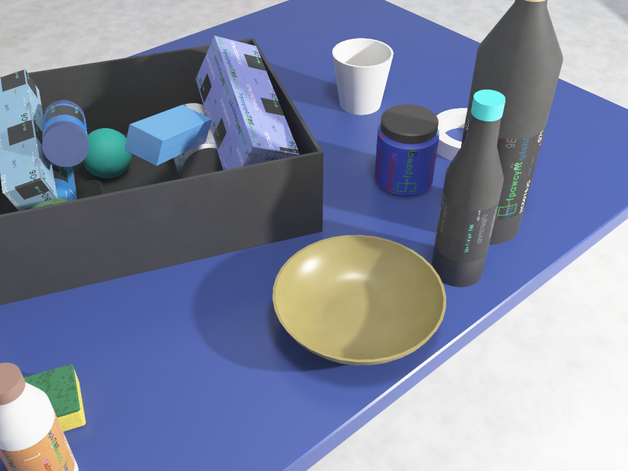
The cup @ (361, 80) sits 1.026 m from the camera.
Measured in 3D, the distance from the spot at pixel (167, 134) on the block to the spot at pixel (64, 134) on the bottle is 0.113 m.
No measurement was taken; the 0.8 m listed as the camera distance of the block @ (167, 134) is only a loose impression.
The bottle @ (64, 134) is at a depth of 0.78 m.
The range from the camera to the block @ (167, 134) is 0.79 m.
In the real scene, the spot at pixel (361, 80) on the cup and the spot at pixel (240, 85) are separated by 0.228 m, point to point.
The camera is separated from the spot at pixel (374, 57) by 1.081 m.
